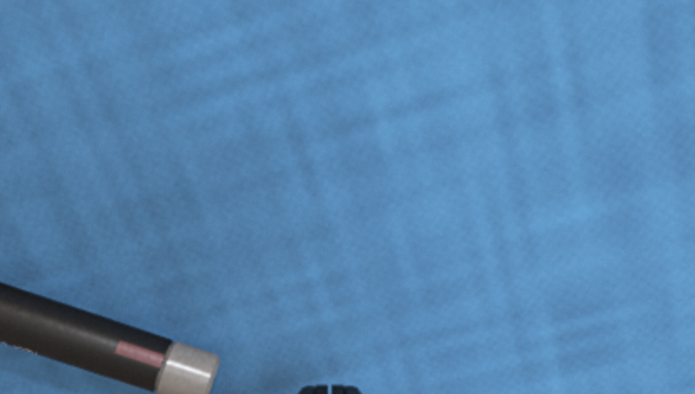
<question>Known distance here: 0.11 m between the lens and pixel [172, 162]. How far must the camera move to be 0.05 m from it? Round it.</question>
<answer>0.06 m</answer>
